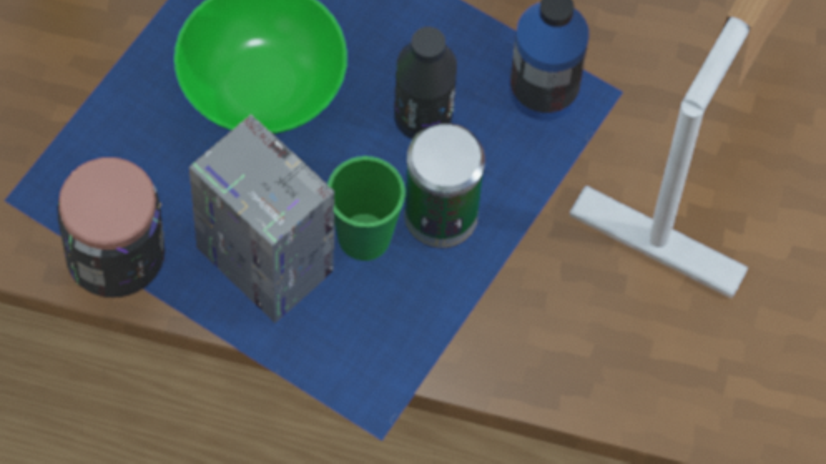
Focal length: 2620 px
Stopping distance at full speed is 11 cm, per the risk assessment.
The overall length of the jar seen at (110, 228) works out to 12 cm.
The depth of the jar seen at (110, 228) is 222 cm.
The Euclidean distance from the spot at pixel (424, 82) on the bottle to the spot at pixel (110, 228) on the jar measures 31 cm.
